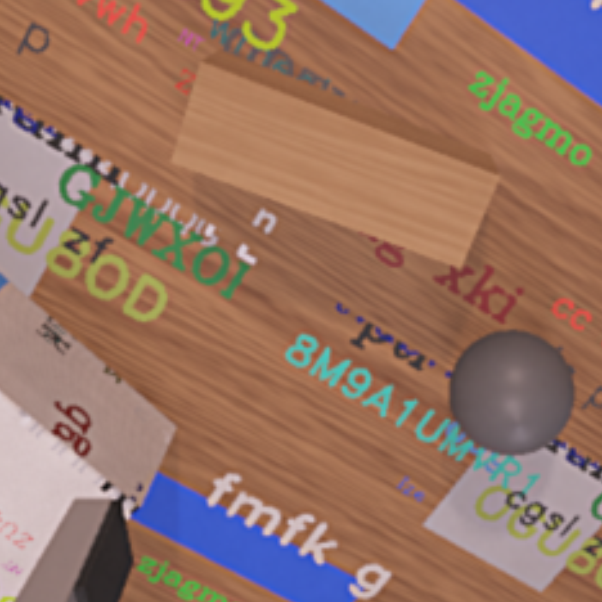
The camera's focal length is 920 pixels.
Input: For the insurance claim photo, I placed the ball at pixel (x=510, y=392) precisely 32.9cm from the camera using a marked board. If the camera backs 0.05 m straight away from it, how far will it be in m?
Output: 0.379 m
